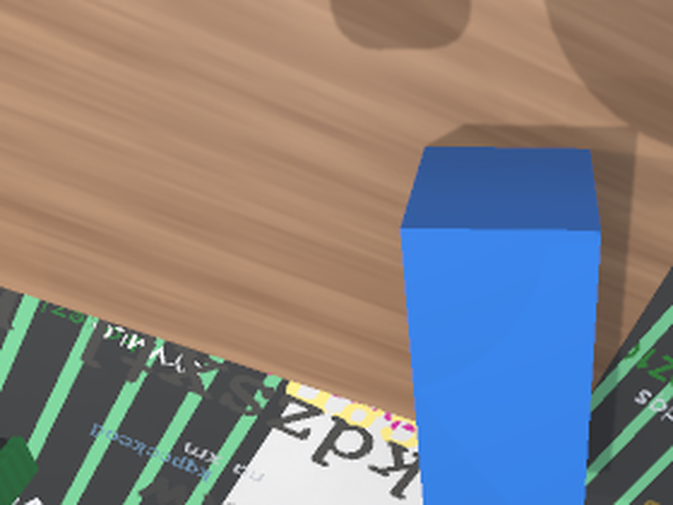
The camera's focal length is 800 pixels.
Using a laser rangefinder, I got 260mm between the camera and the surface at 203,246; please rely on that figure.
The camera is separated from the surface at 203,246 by 260mm.
